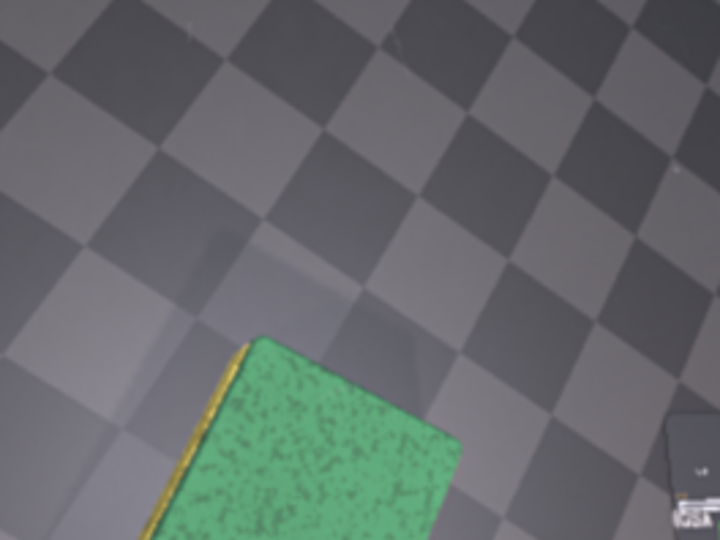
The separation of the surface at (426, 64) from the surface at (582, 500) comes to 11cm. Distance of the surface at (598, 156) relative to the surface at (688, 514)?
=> 9.1cm
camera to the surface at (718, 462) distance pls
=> 26.3cm
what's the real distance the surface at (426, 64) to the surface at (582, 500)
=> 11cm
